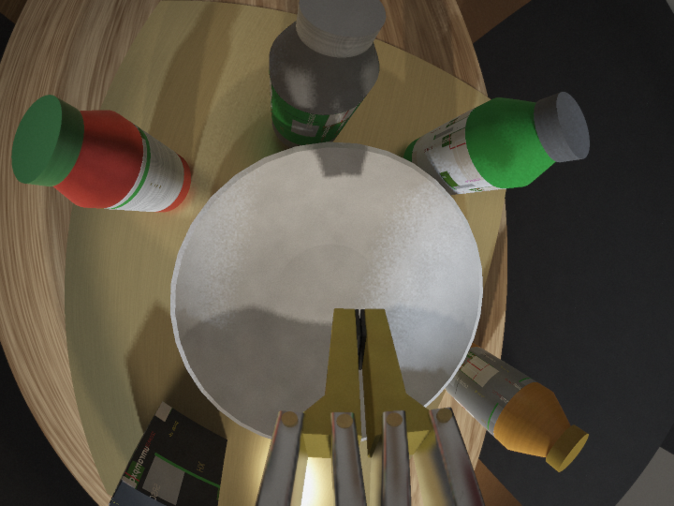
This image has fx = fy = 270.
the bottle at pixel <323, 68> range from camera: 0.085 metres
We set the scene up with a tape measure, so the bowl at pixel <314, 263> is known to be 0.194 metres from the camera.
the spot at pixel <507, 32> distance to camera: 0.416 metres
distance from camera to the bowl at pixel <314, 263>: 0.194 metres
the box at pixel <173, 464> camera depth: 0.132 metres
